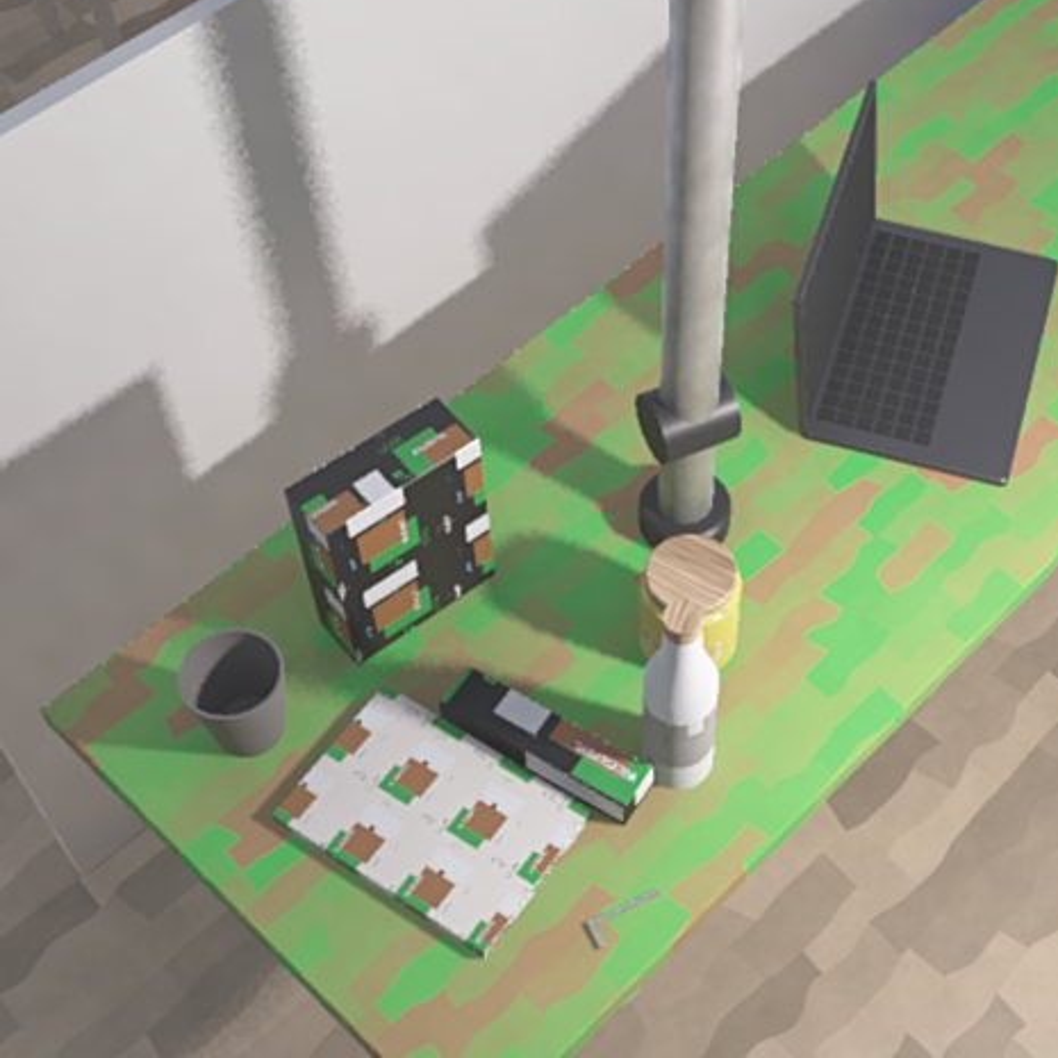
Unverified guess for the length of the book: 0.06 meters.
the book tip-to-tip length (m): 0.22
